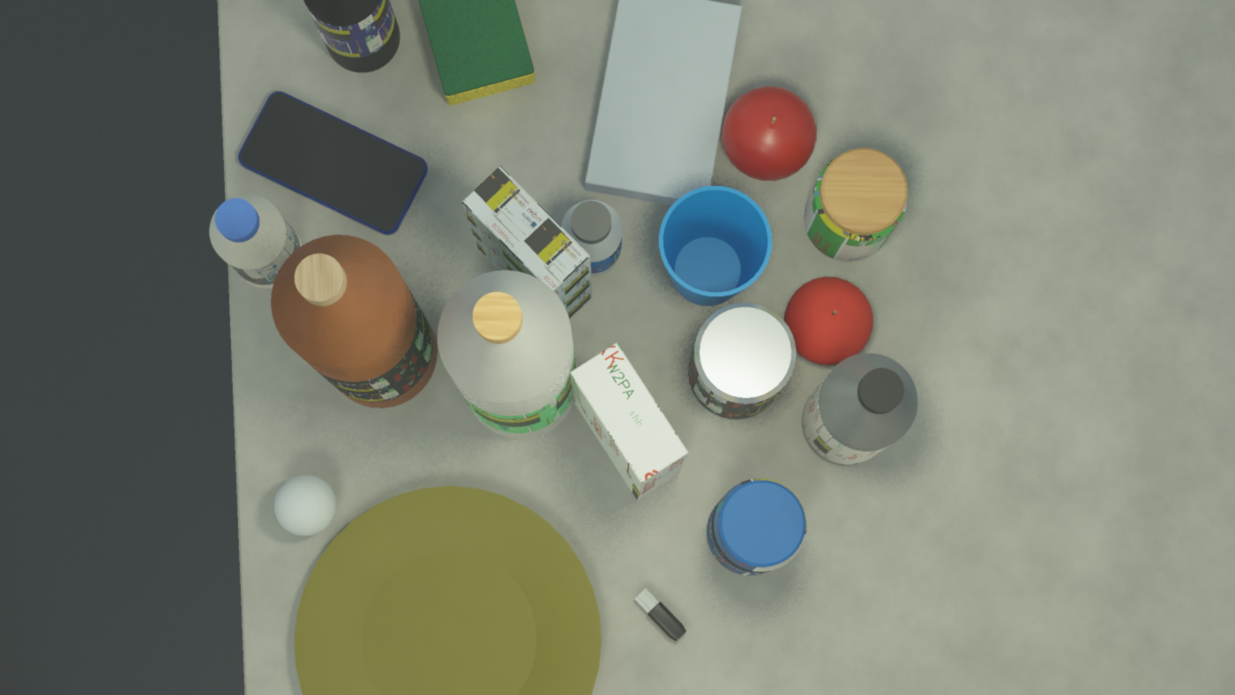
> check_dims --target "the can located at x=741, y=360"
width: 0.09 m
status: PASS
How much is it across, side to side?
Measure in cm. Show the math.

Actual span = 9.0 cm (as stated)
Answer: 9.0 cm
